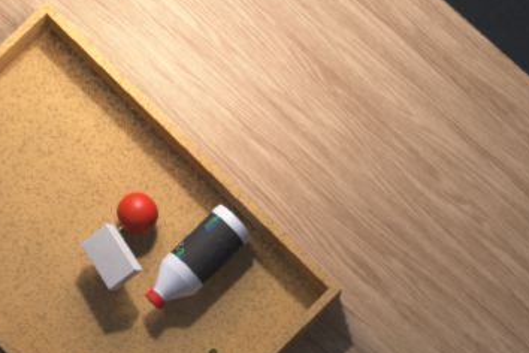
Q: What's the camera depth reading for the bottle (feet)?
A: 12.3 feet.
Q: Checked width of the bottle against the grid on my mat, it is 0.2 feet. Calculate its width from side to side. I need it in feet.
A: 0.2 feet.
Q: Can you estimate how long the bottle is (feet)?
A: 0.5 feet.
